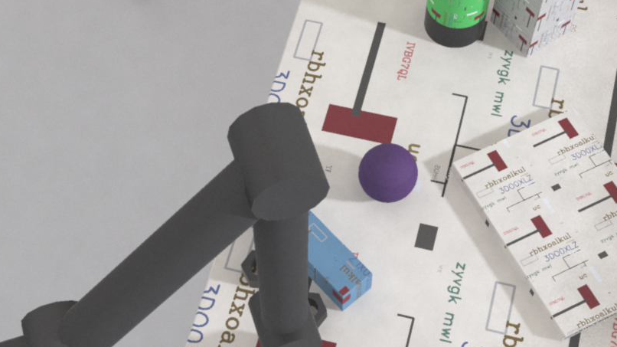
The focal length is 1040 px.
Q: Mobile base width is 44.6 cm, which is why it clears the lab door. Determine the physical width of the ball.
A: 6.7 cm
